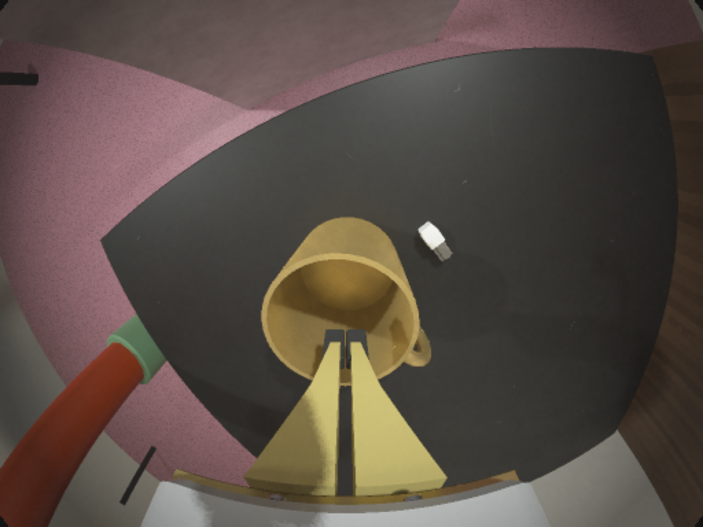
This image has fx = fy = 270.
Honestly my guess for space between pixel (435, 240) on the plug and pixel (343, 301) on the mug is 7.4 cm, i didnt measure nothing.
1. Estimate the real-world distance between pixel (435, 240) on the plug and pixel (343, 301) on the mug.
approx. 9.6 cm
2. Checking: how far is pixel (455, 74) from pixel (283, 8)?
approx. 50.8 cm
